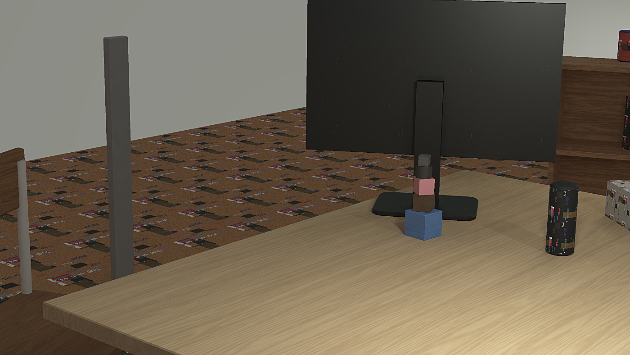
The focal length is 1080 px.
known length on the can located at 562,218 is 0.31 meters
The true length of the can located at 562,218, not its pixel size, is 0.31 meters.
